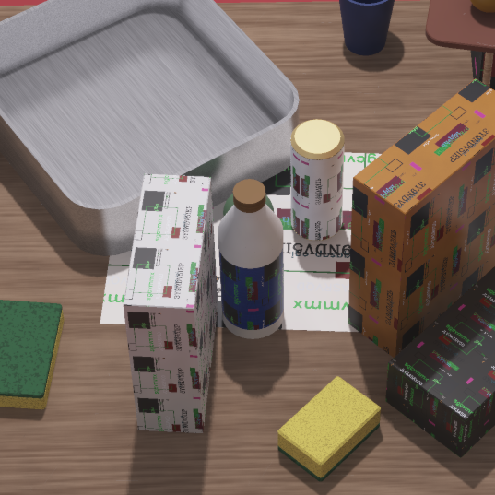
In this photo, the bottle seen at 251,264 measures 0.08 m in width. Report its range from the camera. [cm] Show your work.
Physical size ≈ 8.0 cm (from the question)
Endpoints: (220, 260), (283, 257)
Size in pixels = √((283 − 220)² + (260 − 257)²) = 63 px
Focal length ≈ 1870 px
Distance = focal length × physical size / size in pixels = 1870 × 8.0 / 63 = 237.5 cm
